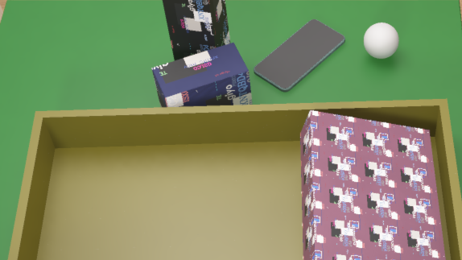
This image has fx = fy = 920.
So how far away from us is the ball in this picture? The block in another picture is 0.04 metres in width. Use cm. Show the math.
Actual span ~ 5.5 cm
Endpoints: (368, 53), (393, 28)
Span in pixels = sqrt((393 - 368)**2 + (53 - 28)**2) = 35 px
Distance from the camera = focal length * actual span / span in pixels = 920 * 5.5 / 35 = 144.6 cm
